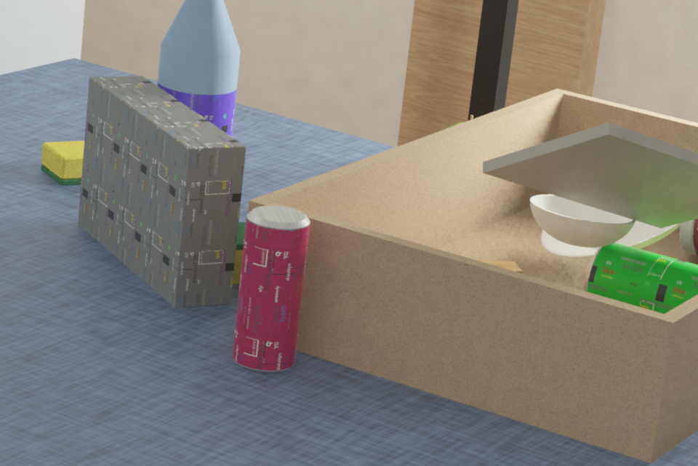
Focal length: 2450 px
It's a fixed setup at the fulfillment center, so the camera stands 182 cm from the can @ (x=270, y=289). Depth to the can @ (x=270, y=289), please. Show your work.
Depth: about 182.0 cm (your figure)
There's nothing to calculate: the depth is 182.0 cm.
